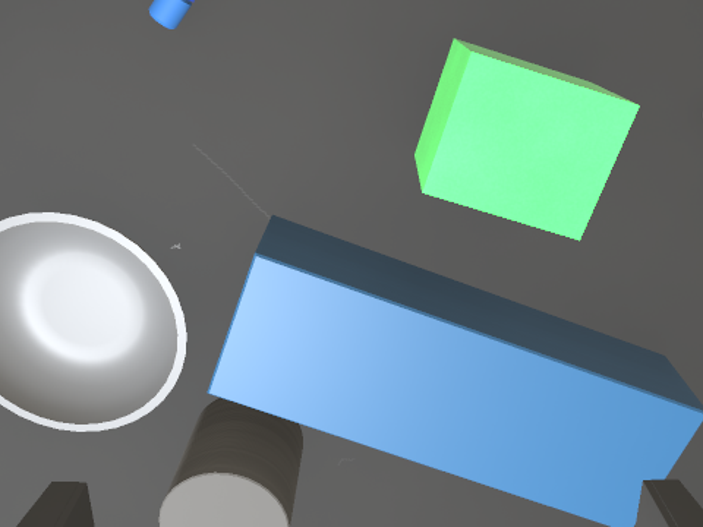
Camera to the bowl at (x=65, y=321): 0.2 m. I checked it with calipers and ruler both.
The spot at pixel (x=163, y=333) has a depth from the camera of 0.2 m.
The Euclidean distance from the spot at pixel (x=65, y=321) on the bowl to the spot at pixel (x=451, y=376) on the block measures 0.11 m.
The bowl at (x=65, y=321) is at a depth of 0.2 m.
